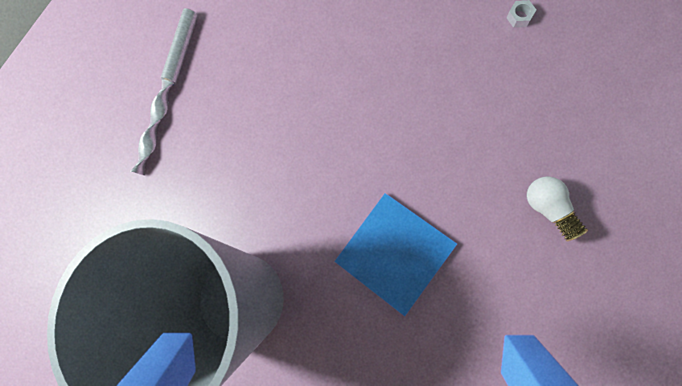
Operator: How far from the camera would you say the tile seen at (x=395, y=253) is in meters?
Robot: approximately 0.22 meters
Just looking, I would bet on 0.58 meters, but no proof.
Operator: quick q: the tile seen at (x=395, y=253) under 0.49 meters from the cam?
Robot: yes
